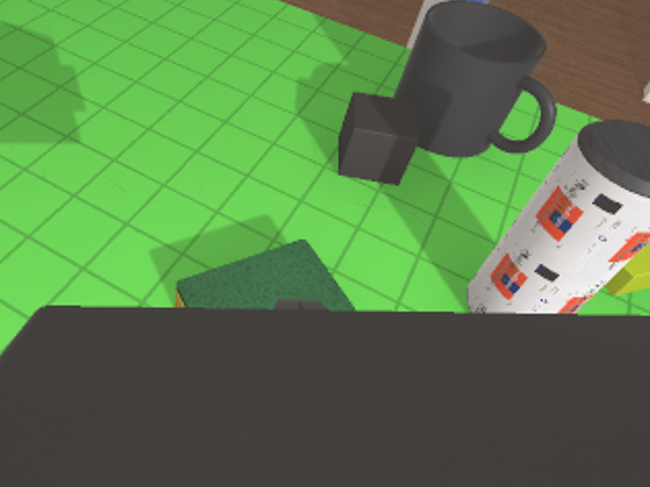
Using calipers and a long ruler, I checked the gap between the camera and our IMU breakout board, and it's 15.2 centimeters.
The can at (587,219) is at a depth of 28.9 centimeters.
